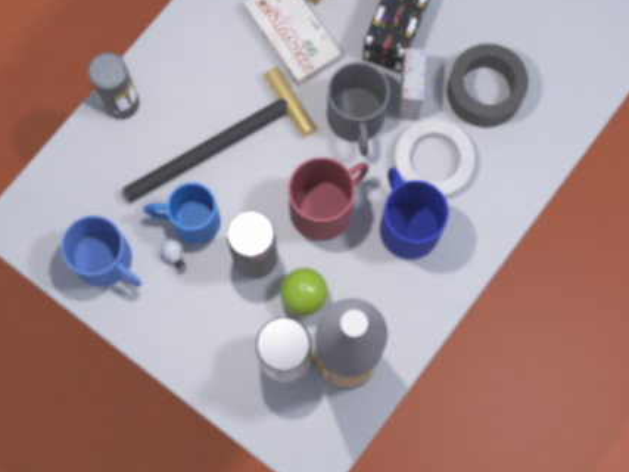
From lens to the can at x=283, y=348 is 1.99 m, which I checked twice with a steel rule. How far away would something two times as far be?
3.98 m

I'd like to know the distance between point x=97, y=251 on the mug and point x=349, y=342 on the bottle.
0.63 m

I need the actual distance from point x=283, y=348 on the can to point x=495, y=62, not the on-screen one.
0.72 m

